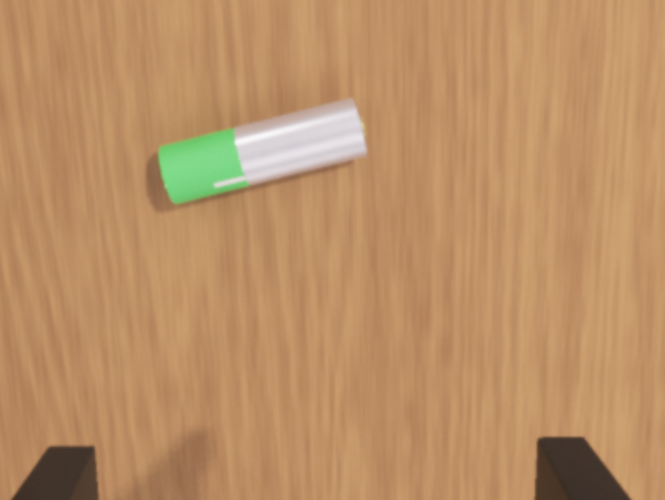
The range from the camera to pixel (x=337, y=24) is 29.8 cm.
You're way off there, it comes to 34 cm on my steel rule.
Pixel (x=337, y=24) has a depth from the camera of 34 cm.
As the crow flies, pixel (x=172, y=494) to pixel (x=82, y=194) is 14.5 cm.
